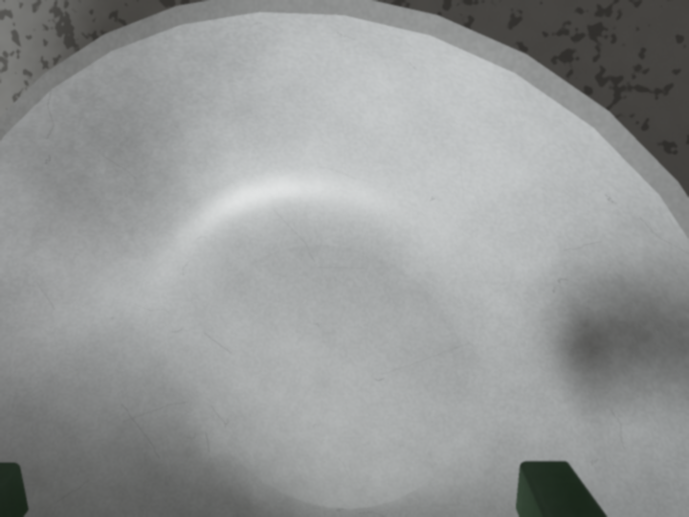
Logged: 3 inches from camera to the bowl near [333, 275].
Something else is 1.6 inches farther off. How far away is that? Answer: 4.6 inches
